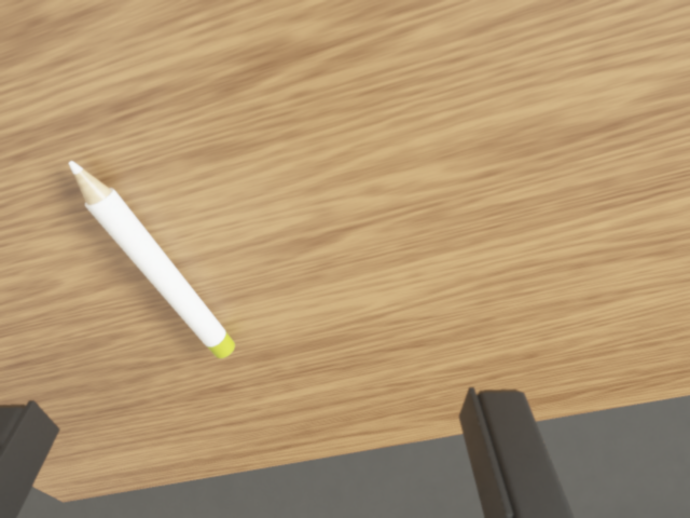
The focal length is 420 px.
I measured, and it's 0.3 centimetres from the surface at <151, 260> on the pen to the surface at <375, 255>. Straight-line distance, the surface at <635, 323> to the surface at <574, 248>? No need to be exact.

7 centimetres.

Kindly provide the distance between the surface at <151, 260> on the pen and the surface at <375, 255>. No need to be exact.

It looks closer to 9 centimetres, so I'd double-check that 0.3 centimetres.

